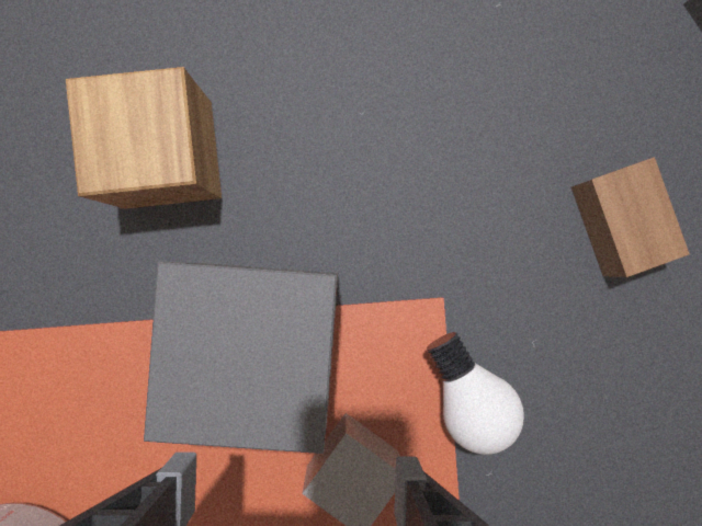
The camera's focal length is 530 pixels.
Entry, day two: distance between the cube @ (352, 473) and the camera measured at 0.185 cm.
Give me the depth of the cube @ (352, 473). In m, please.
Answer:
That 0.185 cm doesn't fit this picture. I'd estimate 0.185 m.
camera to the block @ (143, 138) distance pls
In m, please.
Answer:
0.175 m or so.
